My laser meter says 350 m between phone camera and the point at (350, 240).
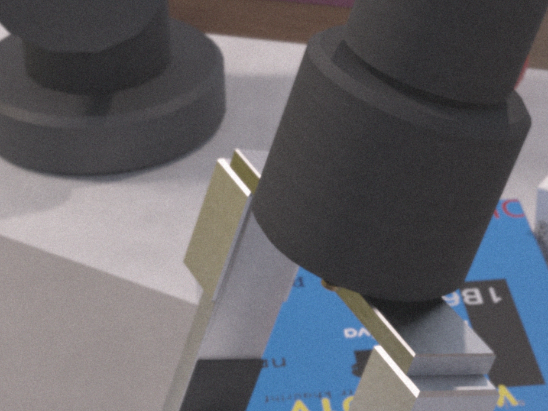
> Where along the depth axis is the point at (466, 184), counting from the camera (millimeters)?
349mm
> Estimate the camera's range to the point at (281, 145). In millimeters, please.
363mm
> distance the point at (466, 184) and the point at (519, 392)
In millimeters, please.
300mm
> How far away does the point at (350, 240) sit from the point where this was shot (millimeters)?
350 m can't be right. It looks like about 353mm.
